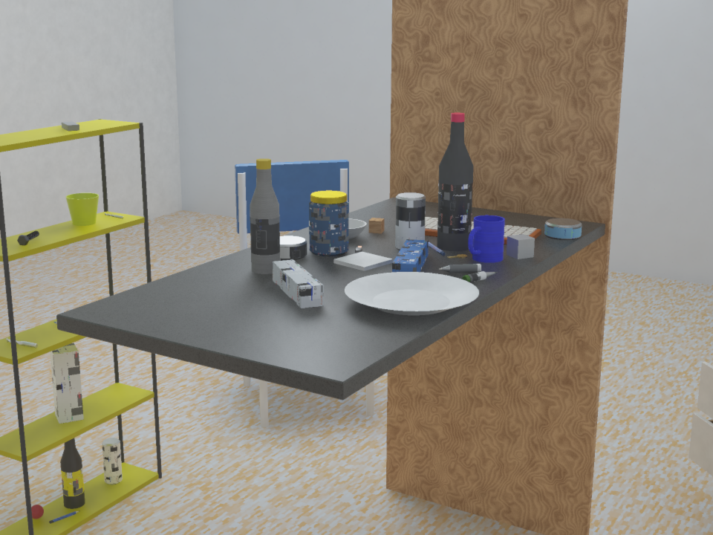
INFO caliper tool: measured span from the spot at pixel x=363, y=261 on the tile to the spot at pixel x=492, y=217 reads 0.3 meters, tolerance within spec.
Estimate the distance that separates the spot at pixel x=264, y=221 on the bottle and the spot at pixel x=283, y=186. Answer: 1.65 meters
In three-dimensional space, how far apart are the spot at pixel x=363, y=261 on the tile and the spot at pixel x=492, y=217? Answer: 0.3 meters
